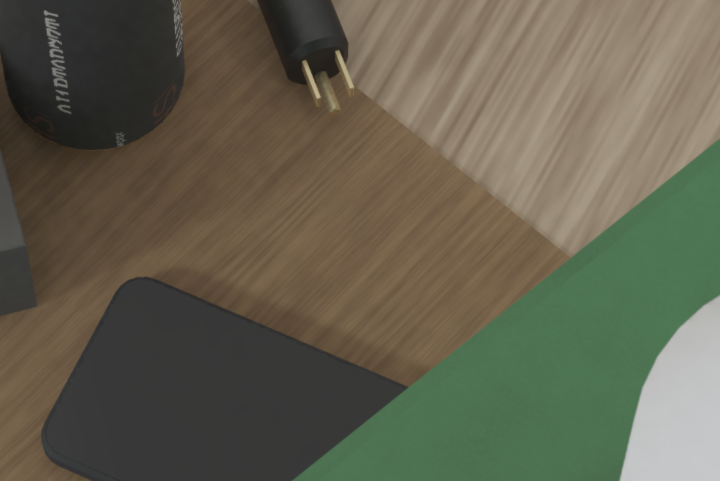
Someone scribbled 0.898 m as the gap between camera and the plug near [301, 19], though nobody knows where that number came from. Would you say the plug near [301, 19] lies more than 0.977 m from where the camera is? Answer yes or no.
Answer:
yes
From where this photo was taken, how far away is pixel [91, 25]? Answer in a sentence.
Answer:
Measured from the camera, pixel [91, 25] is 1.093 m away.
